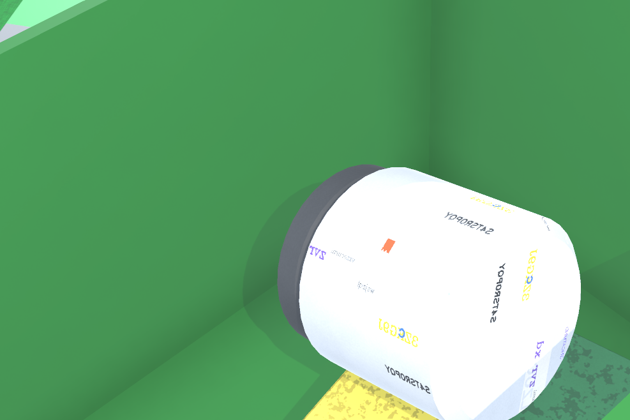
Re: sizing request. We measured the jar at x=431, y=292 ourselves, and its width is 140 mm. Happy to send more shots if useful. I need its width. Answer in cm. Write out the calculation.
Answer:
Actual size = 14.0 cm (as stated)
Answer: 14.0 cm
